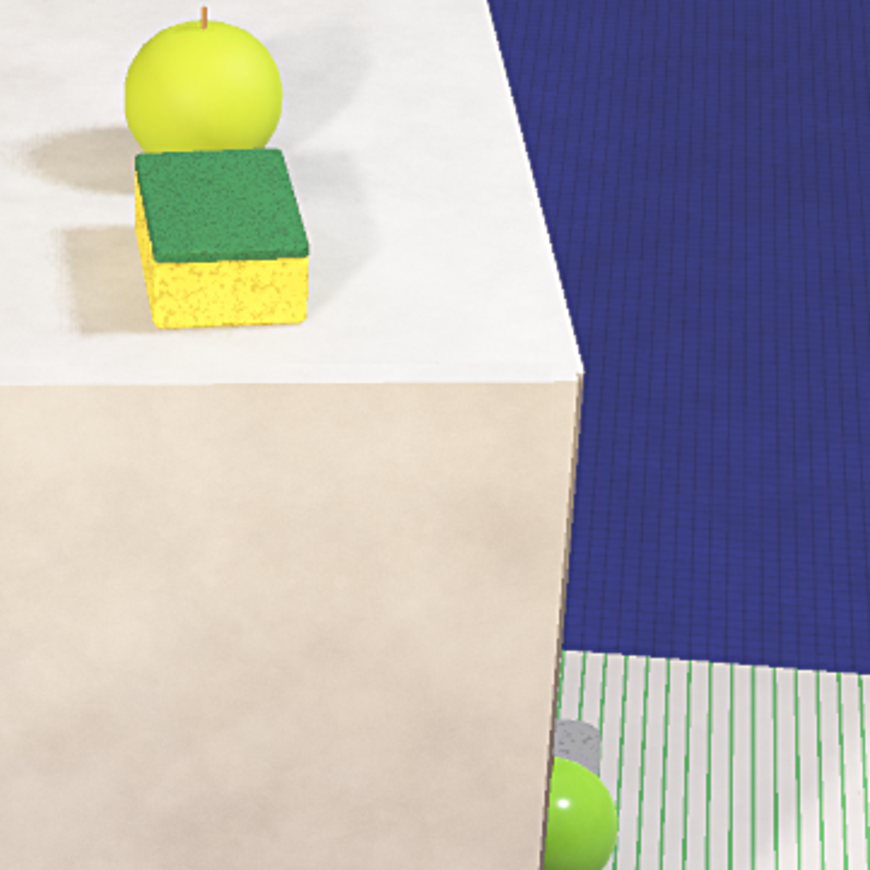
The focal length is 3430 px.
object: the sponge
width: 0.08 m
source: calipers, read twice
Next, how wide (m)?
0.08 m

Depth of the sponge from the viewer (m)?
1.65 m

